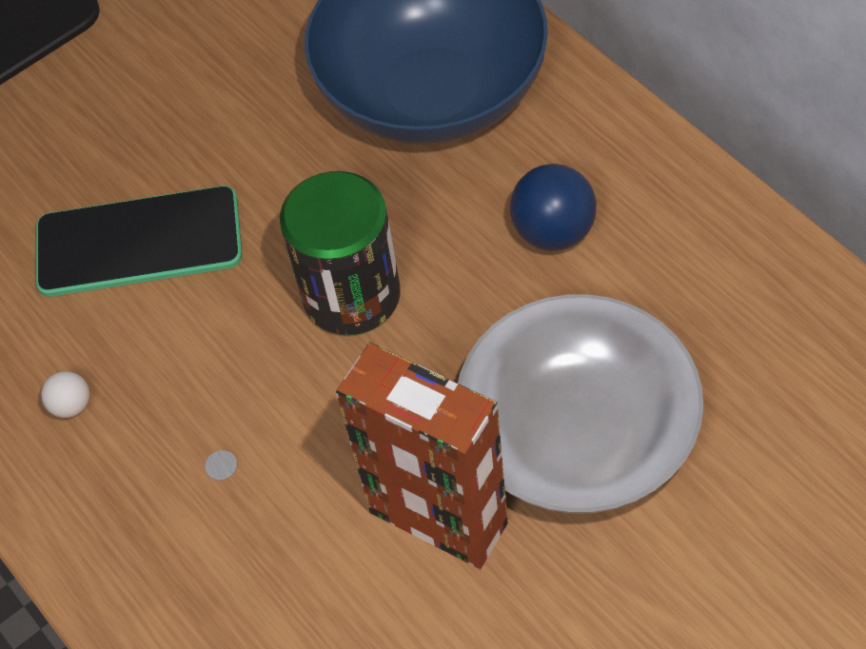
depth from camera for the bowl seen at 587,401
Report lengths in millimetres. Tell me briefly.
The depth at the bowl seen at 587,401 is 1054 millimetres.

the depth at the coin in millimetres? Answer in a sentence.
The z-distance from the camera to the coin is 1045 millimetres.

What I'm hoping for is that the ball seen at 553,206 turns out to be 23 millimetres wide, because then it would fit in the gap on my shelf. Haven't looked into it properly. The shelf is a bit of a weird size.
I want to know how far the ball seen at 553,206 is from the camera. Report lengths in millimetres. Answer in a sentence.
Along the camera's viewing axis, the ball seen at 553,206 is 1074 millimetres out.

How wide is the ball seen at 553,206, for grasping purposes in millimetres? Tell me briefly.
In reality, the ball seen at 553,206 is 63 millimetres wide.

